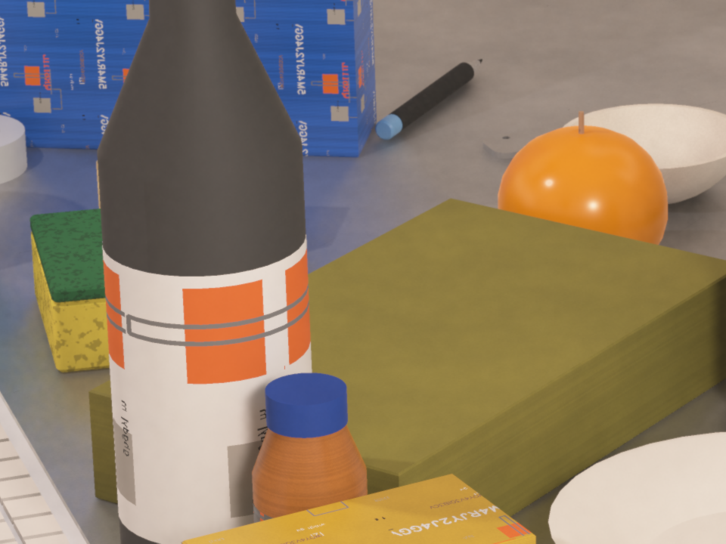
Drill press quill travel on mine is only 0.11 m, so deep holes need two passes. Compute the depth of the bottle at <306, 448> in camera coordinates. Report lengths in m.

About 1.54 metres.

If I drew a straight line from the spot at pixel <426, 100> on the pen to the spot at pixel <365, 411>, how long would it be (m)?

About 0.48 metres.

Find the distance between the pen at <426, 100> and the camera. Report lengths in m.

About 2.13 metres.

